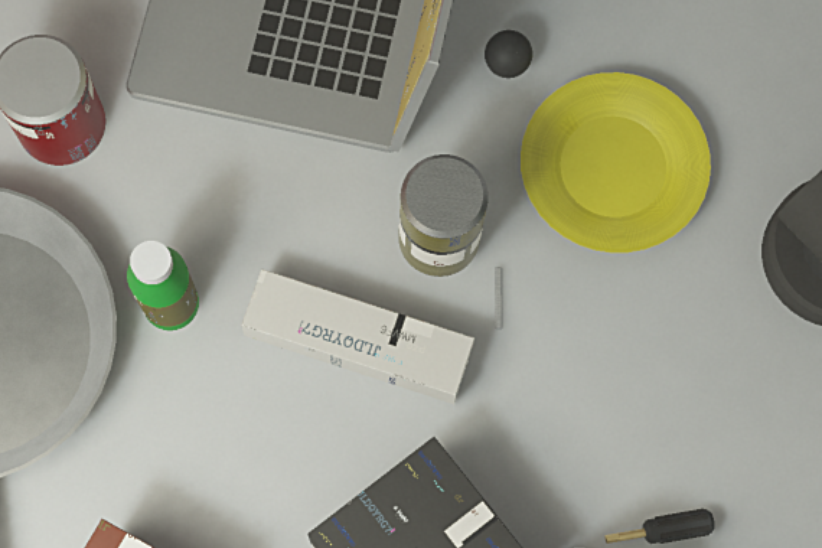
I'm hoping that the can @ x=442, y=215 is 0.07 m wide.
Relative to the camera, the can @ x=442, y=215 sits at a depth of 1.31 m.
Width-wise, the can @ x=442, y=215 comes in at 0.06 m.
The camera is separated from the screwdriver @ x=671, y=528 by 1.35 m.
